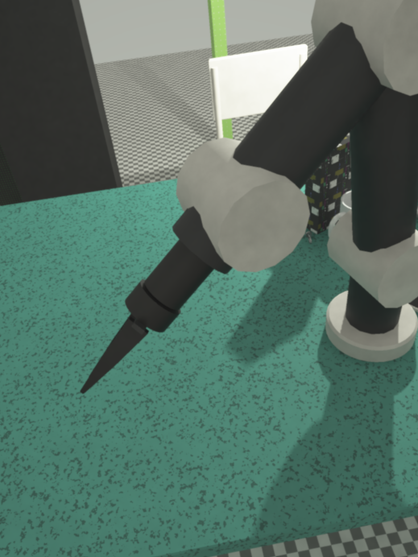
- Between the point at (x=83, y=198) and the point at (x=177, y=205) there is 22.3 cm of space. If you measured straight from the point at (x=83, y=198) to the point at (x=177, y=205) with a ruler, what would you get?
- 22.3 cm.
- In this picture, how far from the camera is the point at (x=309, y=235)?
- Roughly 91.8 cm.
